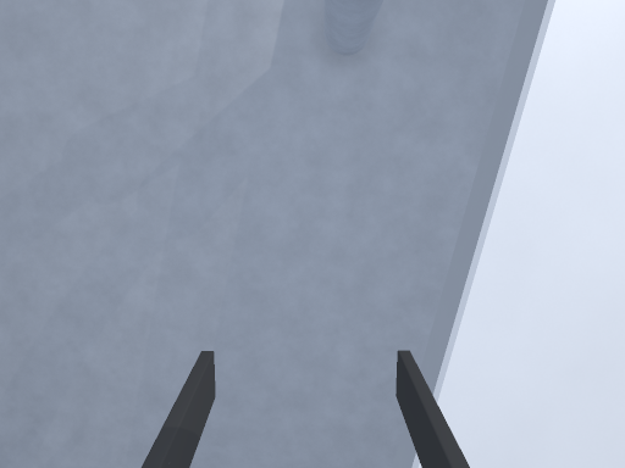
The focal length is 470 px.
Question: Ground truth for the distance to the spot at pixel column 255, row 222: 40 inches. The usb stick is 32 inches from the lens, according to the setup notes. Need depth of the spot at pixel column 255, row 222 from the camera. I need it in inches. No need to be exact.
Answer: 40 inches

